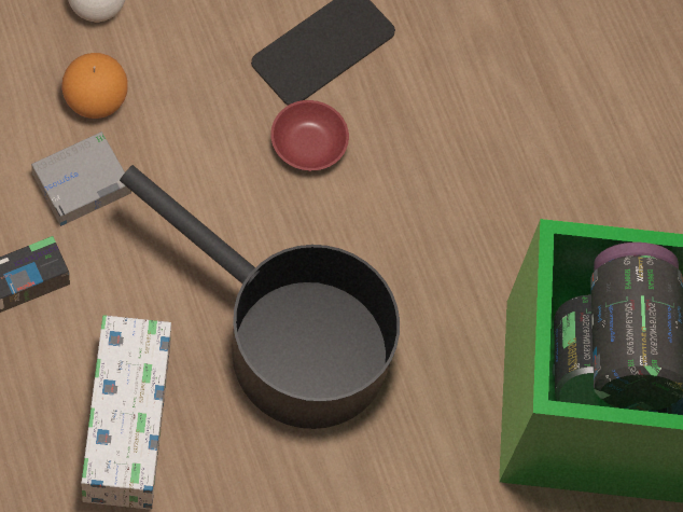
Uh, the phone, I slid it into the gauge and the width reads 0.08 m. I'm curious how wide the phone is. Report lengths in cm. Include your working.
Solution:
Real size = 8.0 cm (your figure)
No estimate is needed, so the answer is 8.0 cm.
